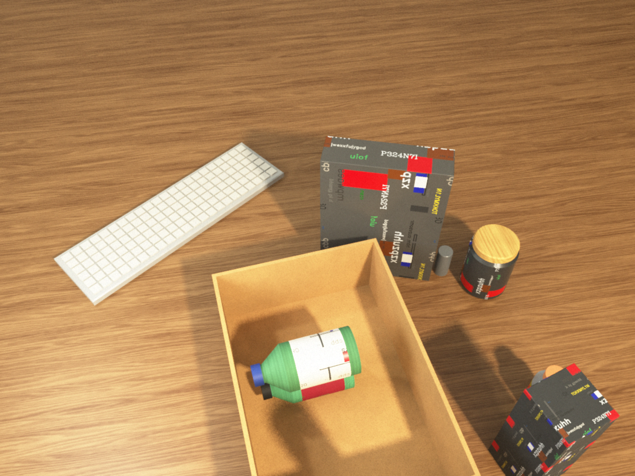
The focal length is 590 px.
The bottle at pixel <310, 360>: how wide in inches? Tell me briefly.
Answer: I'd say 2.6 inches.
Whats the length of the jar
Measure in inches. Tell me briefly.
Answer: Probably 5 inches.
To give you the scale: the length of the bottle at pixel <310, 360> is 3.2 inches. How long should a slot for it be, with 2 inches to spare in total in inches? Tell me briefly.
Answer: That comes to 5.2 inches.
